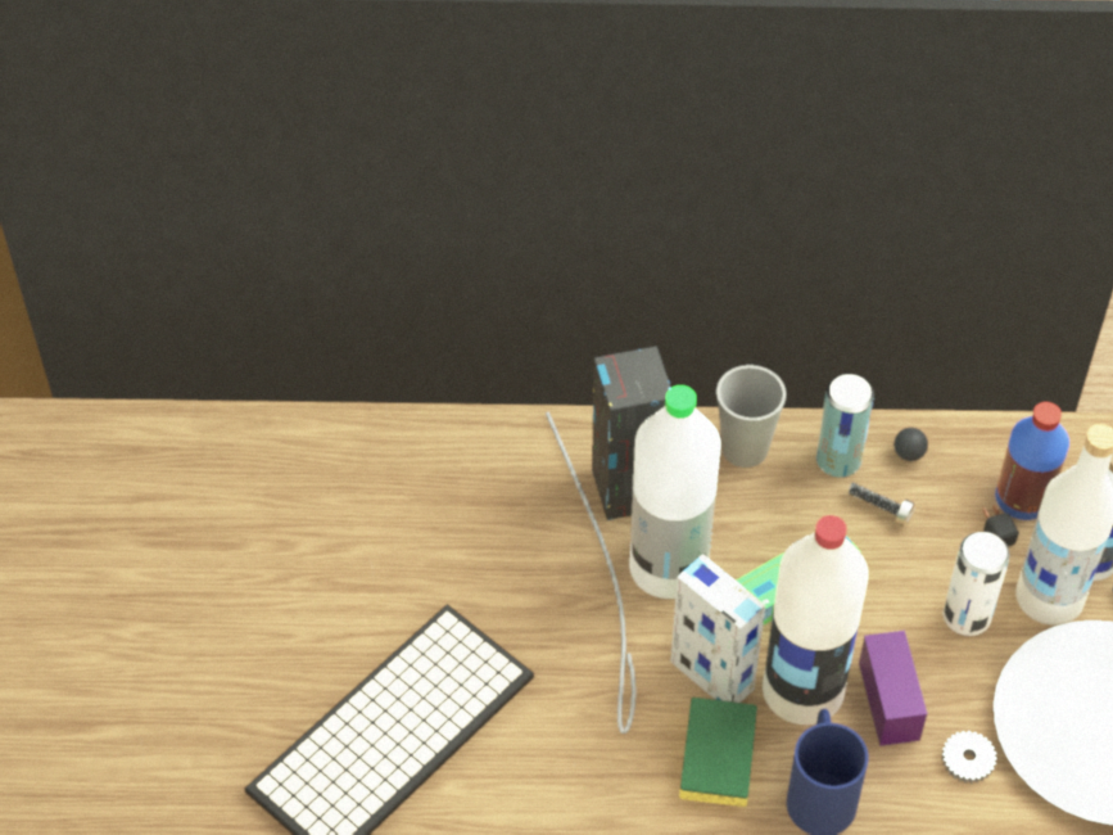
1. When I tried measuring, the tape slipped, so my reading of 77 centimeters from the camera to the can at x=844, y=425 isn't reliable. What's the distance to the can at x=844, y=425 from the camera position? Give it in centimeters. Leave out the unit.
249
